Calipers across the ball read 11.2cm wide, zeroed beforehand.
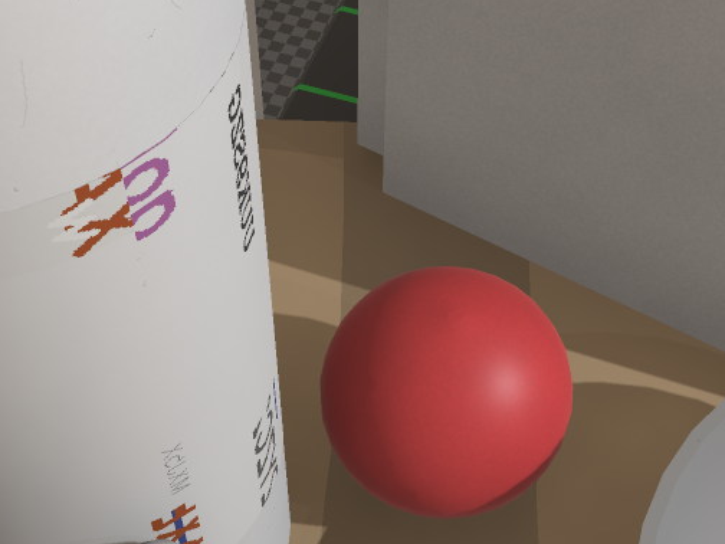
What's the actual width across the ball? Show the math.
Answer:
Actual size ≈ 11.2 cm (given)
No estimate is needed, so the answer is 11.2 cm.
